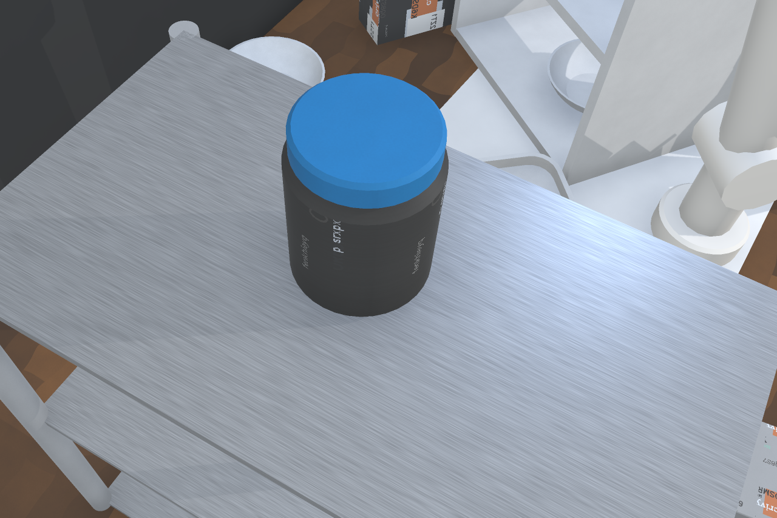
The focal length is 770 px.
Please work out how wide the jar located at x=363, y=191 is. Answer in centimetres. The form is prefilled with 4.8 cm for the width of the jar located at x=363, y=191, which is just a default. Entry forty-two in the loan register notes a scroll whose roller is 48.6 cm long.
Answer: 6.7
